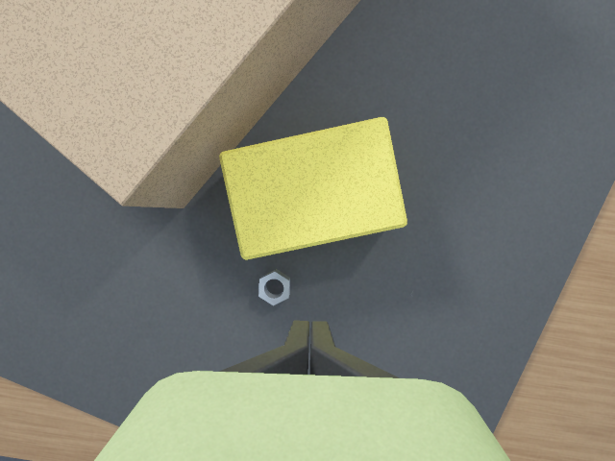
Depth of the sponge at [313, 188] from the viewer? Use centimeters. 17.9
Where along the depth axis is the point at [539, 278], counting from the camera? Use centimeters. 21.7
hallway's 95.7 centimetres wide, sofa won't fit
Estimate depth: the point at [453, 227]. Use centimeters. 21.6
